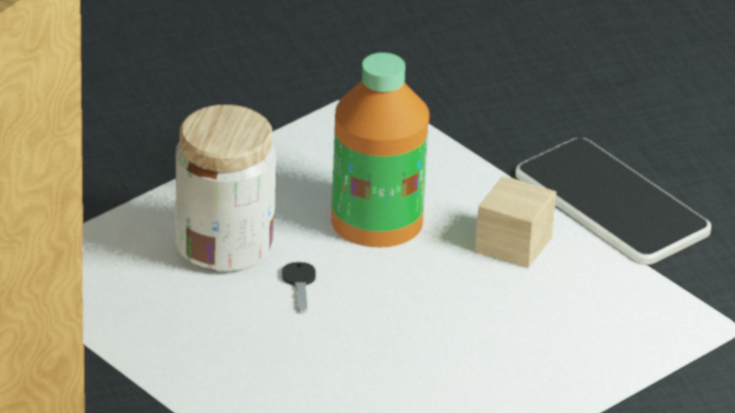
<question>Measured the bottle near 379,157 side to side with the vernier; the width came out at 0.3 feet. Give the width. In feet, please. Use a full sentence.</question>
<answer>The bottle near 379,157 measures 0.3 feet across.</answer>
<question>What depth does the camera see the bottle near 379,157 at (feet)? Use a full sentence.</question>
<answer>Along the camera's viewing axis, the bottle near 379,157 is 13.1 feet out.</answer>
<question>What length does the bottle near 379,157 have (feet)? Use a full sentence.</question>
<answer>The overall length of the bottle near 379,157 works out to 0.7 feet.</answer>
